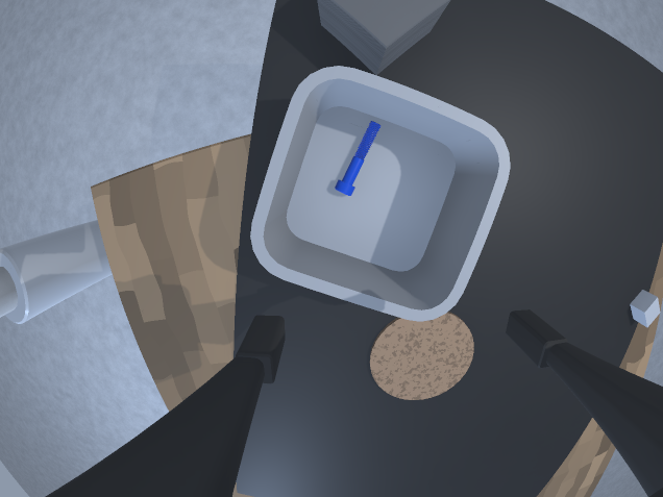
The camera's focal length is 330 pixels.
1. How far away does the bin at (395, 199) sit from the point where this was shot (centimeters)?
22.1 cm.
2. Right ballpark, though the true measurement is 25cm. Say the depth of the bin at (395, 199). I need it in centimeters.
25 cm.
